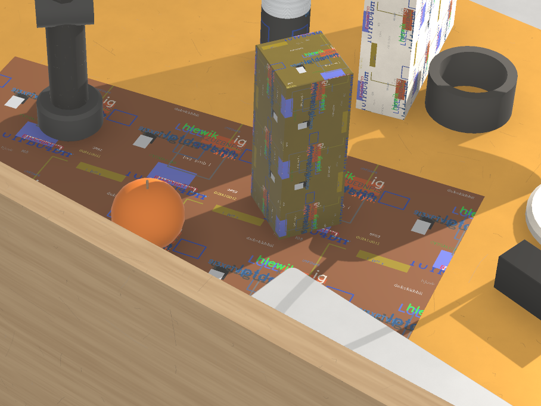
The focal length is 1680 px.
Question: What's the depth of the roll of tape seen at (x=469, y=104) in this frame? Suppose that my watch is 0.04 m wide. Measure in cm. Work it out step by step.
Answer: True span ≈ 9.6 cm
Opposite edges: (427, 82), (514, 96)
Span in pixels = √((514 − 427)² + (96 − 82)²) = 88 px
Distance from the camera = focal length × true span / span in pixels = 1680 × 9.6 / 88 = 183.3 cm
